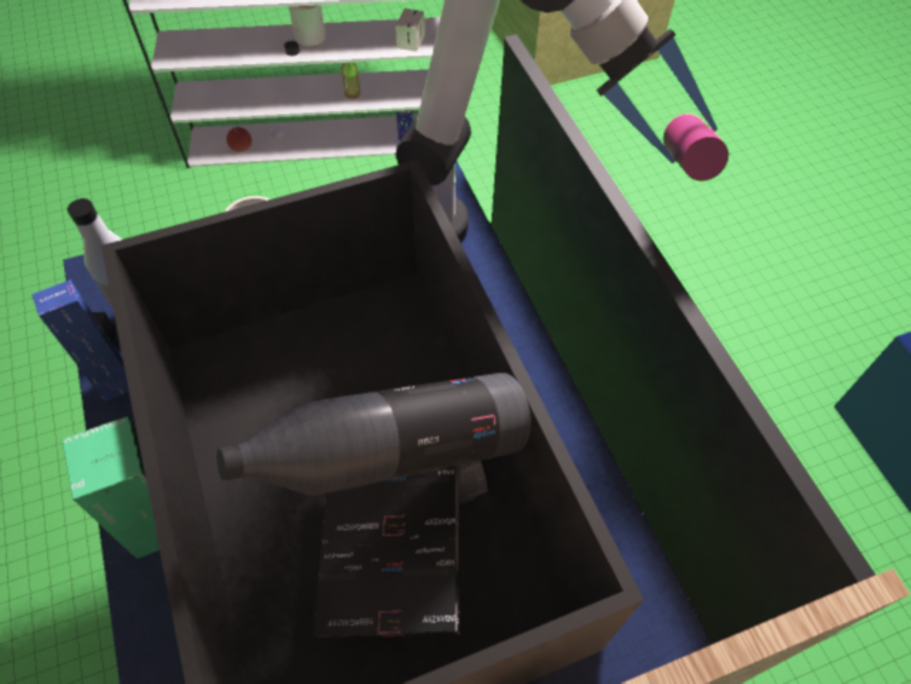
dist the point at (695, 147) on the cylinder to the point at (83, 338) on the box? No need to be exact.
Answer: 76 centimeters
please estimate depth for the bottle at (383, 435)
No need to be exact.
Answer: 73 centimeters
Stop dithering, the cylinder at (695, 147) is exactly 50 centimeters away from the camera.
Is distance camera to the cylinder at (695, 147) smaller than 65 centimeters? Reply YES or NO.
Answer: YES
